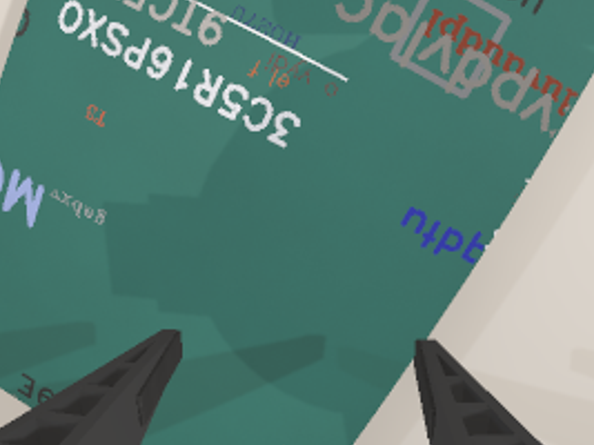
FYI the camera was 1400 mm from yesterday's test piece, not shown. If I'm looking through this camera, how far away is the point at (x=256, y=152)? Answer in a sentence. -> It's about 142 mm away.
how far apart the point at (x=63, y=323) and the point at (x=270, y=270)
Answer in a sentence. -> They're about 63 mm apart.
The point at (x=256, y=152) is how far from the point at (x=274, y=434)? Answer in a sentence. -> My estimate is 77 mm.
